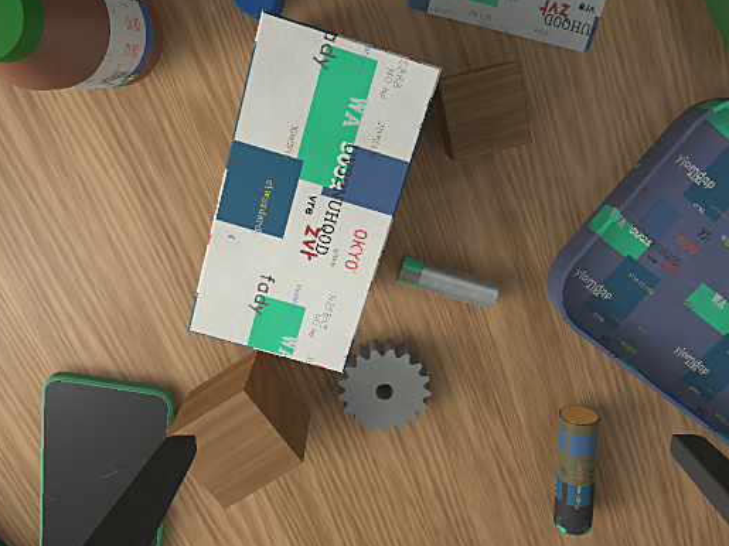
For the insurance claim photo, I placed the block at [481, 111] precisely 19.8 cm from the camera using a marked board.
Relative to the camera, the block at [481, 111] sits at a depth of 19.8 cm.
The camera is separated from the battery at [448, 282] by 23.1 cm.
